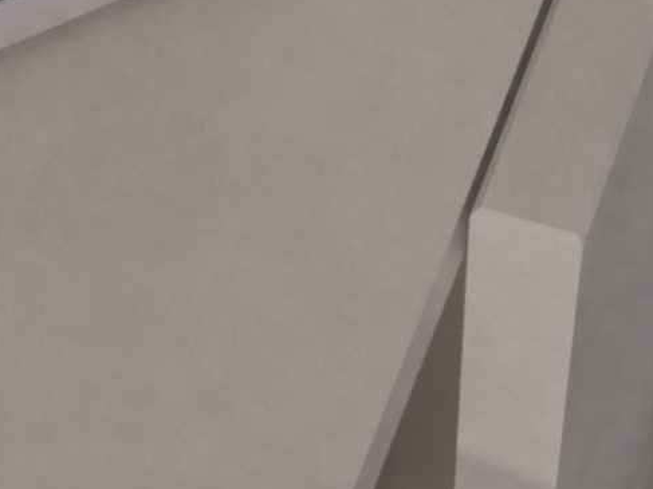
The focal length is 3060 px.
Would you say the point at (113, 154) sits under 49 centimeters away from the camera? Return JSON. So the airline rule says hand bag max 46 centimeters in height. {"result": true}
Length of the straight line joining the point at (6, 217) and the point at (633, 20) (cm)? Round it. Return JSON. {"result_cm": 8}
